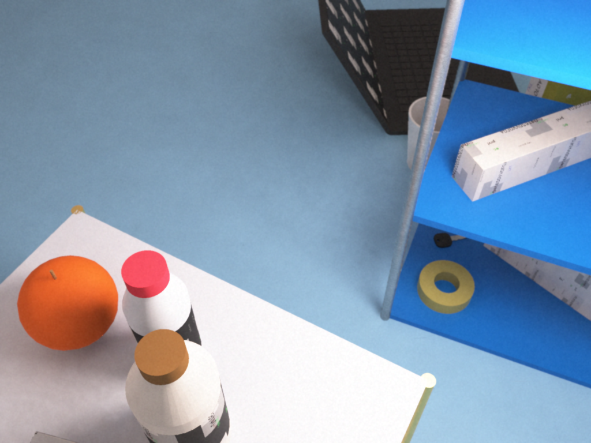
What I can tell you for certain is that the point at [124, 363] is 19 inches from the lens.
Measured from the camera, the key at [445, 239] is 31.4 inches away.
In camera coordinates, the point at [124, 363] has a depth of 19 inches.
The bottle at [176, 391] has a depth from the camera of 13.8 inches.
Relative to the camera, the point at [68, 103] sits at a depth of 39.3 inches.
